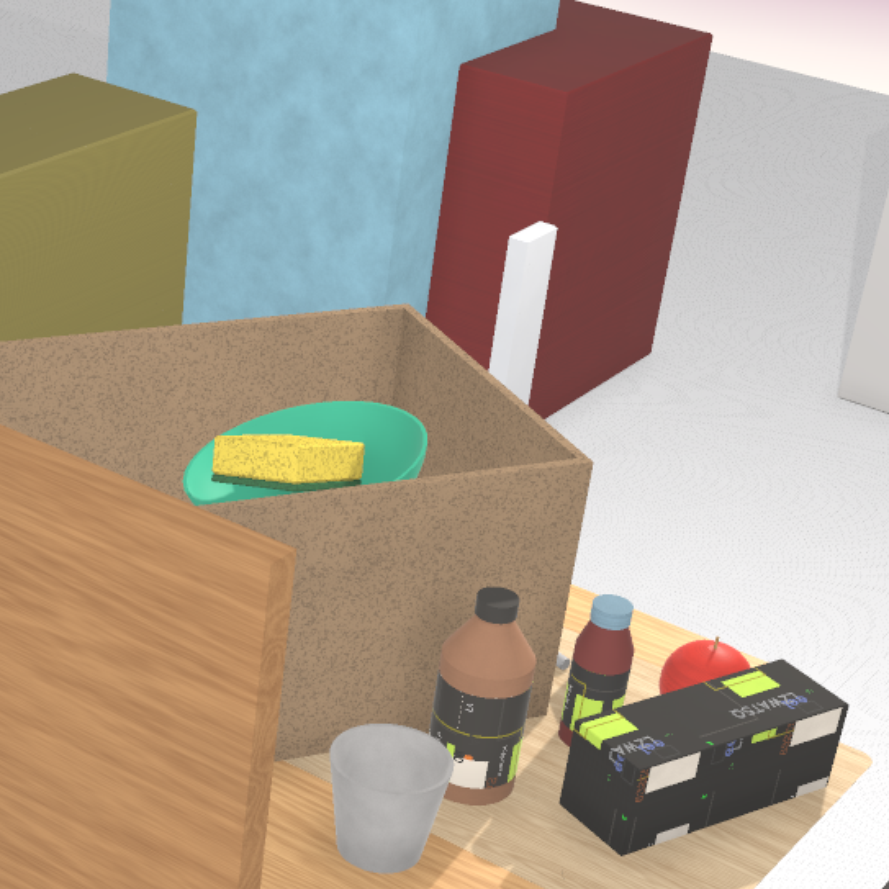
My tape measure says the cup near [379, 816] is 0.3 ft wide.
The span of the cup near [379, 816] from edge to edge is 0.3 ft.
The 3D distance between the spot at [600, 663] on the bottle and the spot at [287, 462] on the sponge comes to 1.2 ft.
